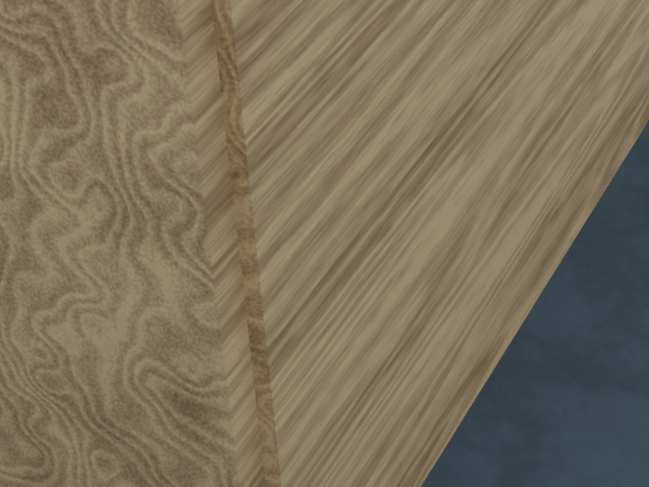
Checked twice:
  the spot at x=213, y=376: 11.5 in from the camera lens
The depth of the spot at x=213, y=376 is 11.5 in.
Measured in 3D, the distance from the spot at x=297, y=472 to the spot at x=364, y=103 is 2.8 in.
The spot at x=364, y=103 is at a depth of 12.2 in.
